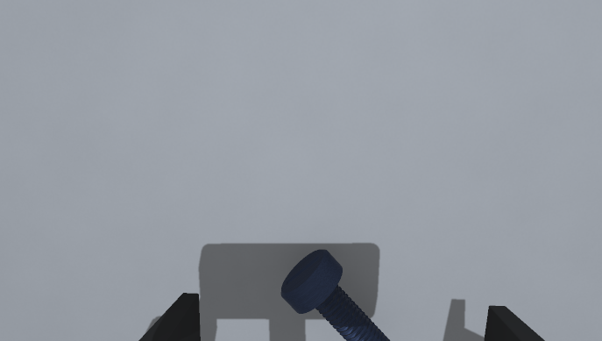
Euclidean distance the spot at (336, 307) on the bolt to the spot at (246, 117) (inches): 2.9
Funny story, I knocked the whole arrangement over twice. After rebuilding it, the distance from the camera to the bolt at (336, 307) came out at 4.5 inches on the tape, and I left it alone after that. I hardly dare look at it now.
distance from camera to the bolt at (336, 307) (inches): 4.5
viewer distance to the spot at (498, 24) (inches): 4.4
